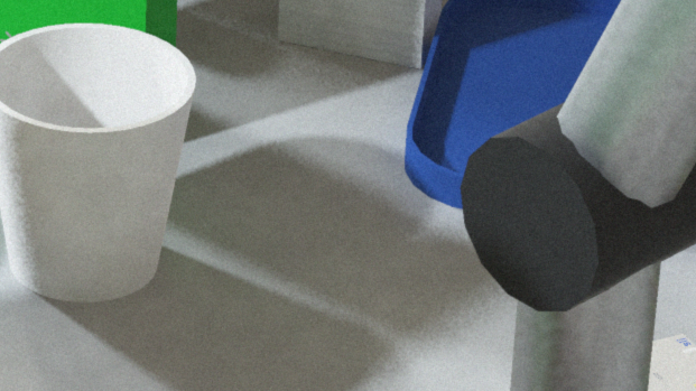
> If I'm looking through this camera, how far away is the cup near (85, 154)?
approx. 5.3 feet
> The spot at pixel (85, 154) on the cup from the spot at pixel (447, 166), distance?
approx. 0.6 feet
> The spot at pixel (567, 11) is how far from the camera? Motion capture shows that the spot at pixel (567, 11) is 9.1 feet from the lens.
9.1 feet
